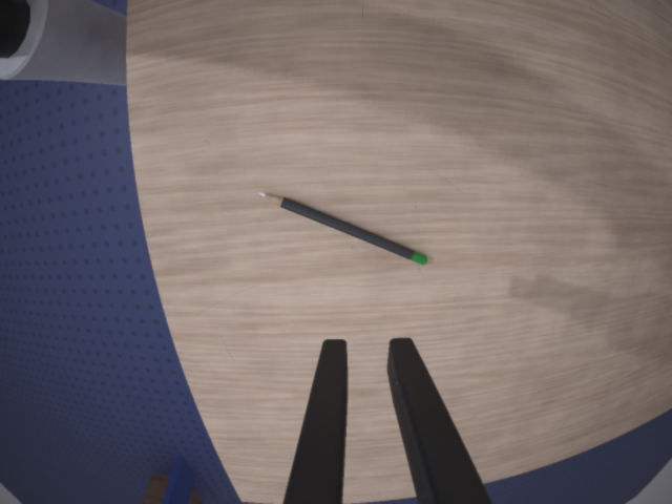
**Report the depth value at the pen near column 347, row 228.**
23 centimeters

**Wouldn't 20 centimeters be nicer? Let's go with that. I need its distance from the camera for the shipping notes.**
23 centimeters

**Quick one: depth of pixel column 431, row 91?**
20.3 centimeters

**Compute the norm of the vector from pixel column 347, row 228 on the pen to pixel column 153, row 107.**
16.4 centimeters

